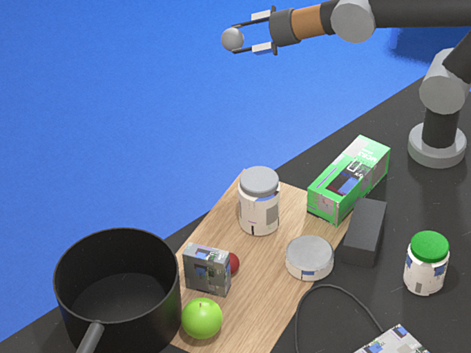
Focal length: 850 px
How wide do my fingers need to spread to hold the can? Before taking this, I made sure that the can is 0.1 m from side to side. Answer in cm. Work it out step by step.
Real size = 10.0 cm (your figure)
There's nothing to calculate: the width is 10.0 cm.
